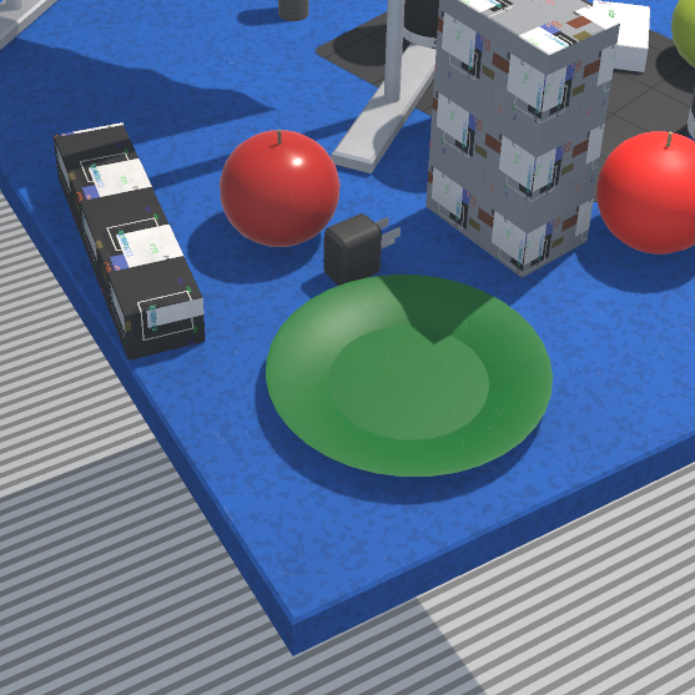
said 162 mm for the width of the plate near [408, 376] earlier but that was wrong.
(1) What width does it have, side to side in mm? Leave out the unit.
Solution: 166
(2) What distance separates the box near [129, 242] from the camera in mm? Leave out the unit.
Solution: 890
